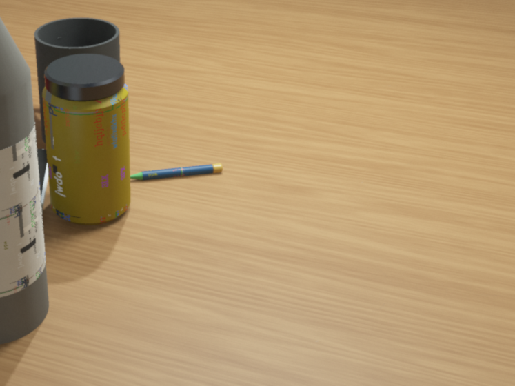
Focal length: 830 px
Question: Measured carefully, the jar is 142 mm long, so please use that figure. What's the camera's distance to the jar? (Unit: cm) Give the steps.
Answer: True span ≈ 14.2 cm (as stated)
Edge pixels: (83, 53), (92, 225)
Span in pixels = √((92 - 83)² + (225 - 53)²) = 172 px
Depth = focal length · true span / span in pixels = 830 · 14.2 / 172 = 68.5 cm
